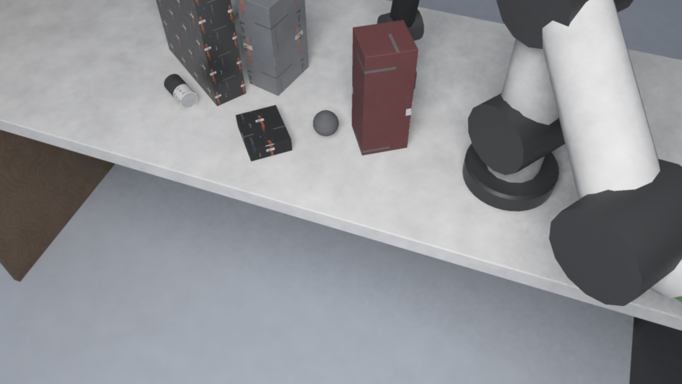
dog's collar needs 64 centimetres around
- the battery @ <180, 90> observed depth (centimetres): 103.5
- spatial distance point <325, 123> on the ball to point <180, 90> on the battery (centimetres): 26.3
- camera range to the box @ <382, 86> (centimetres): 87.5
